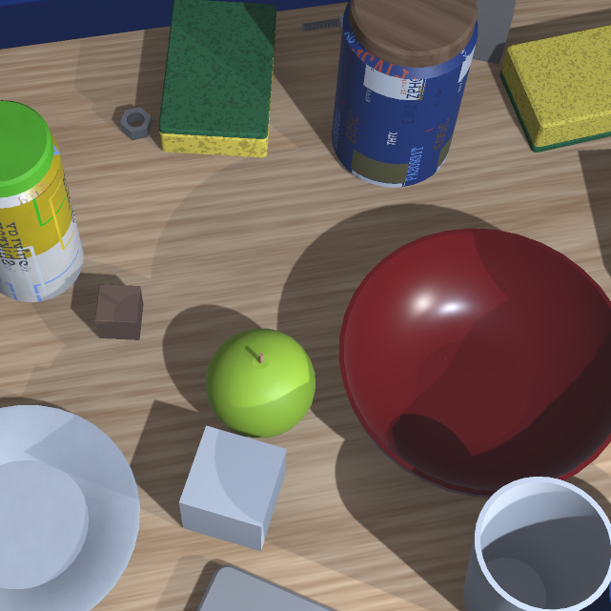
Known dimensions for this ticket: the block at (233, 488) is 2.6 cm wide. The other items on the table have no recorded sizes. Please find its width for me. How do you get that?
Actual size = 2.6 cm (your figure)
So the width is 2.6 cm.
